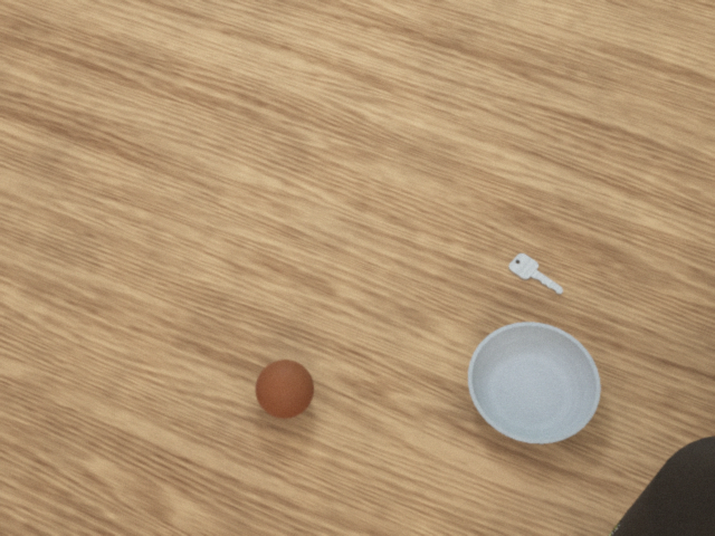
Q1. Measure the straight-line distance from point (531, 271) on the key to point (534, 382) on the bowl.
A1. about 10 cm

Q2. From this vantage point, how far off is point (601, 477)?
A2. about 72 cm

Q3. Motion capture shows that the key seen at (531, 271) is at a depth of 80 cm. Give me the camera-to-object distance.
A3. 80 cm

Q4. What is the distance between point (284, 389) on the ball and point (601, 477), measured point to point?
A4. about 24 cm

